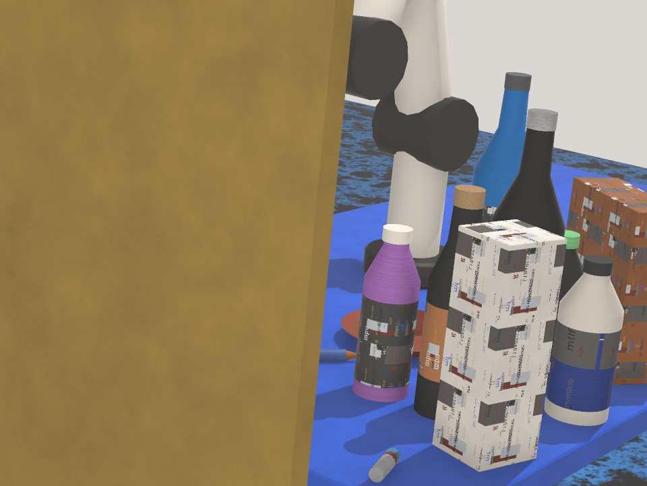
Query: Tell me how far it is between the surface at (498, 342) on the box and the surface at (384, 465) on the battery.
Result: ~14.9 cm.
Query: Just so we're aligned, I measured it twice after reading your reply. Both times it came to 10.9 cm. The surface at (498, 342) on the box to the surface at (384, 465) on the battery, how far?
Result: 10.9 cm.
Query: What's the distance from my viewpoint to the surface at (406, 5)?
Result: ~125.4 cm.
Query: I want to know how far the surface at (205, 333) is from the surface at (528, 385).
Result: ~29.9 cm.
